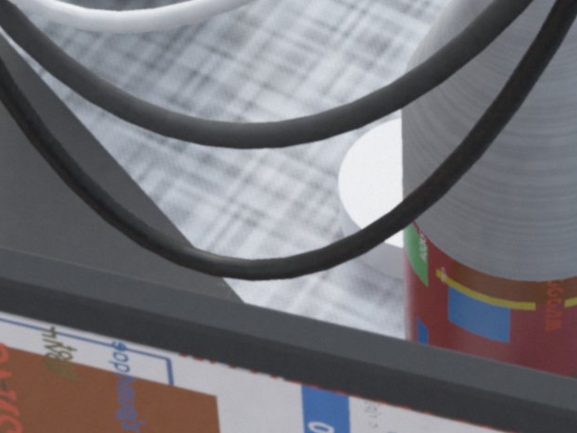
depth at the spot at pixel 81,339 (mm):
548
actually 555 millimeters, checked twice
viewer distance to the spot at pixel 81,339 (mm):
555
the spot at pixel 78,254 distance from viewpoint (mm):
1105
